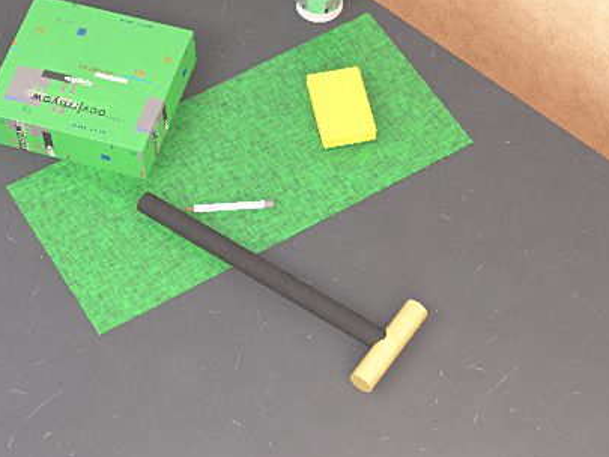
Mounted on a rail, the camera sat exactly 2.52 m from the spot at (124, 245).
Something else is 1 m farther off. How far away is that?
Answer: 3.52 m
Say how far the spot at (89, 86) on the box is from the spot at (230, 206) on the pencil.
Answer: Approx. 0.27 m
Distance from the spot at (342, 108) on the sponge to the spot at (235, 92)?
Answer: Approx. 0.17 m
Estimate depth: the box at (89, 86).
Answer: Approx. 2.58 m
